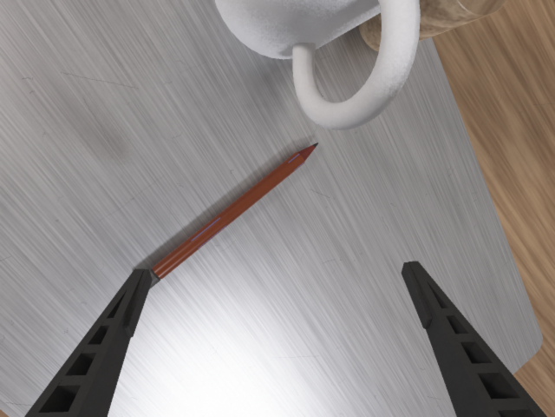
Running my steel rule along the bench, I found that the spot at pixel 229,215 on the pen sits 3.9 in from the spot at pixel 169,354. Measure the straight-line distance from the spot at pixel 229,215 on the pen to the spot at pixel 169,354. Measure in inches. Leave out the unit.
3.9

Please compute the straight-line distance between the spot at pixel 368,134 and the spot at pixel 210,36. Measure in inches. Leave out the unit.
4.7

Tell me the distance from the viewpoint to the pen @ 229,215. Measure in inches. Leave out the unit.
8.5

